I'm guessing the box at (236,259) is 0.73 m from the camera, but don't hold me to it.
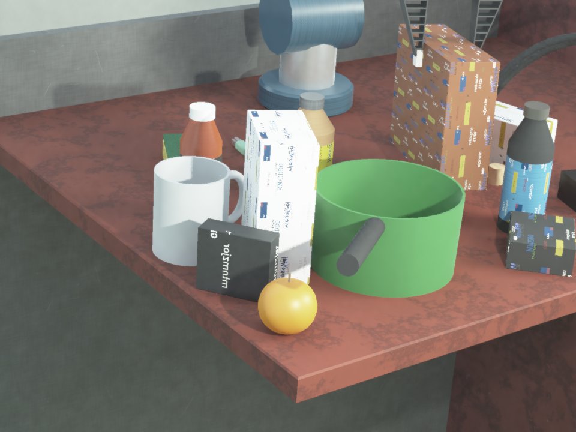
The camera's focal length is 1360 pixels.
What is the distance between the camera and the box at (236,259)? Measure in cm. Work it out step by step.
Physical span ≈ 8.7 cm
Edges: (197, 252), (276, 269)
Span in pixels = √((276 − 197)² + (269 − 252)²) = 81 px
Depth = focal length × physical span / span in pixels = 1360 × 8.7 / 81 = 146.1 cm
